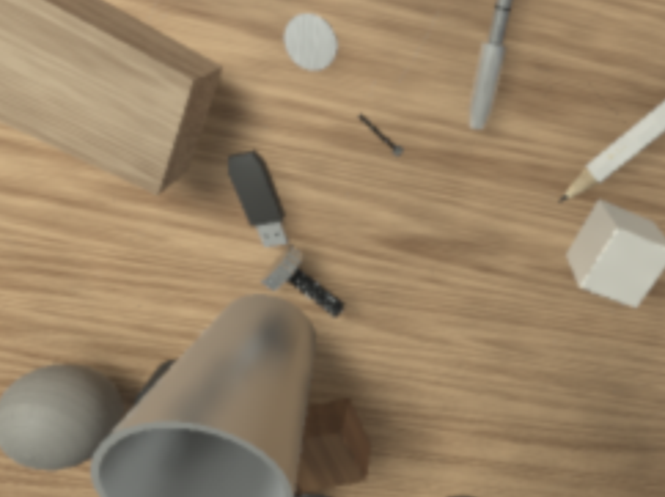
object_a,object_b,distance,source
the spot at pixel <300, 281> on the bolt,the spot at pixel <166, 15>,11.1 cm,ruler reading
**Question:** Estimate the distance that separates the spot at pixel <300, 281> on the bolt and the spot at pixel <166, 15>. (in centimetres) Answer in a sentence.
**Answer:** The Euclidean distance from the spot at pixel <300, 281> on the bolt to the spot at pixel <166, 15> measures 11.1 cm.

